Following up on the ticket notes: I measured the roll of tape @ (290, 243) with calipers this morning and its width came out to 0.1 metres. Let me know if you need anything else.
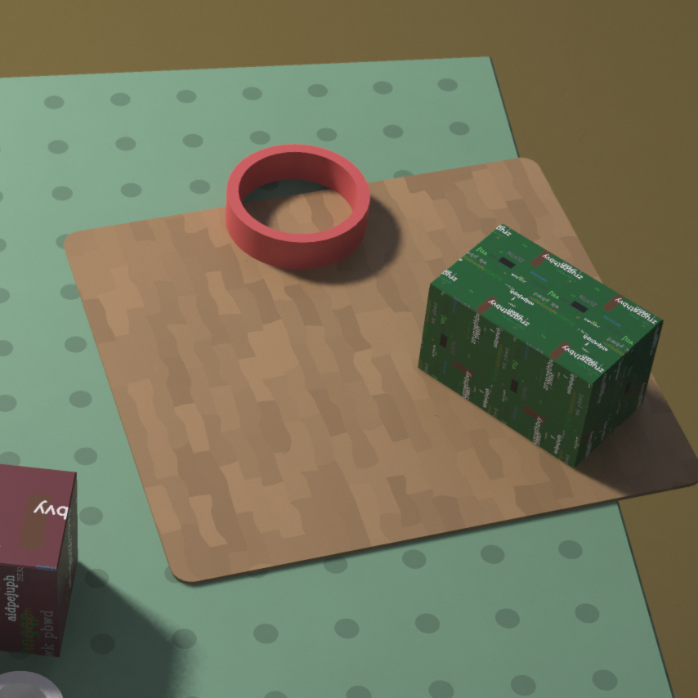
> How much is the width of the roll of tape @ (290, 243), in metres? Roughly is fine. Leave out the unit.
0.1
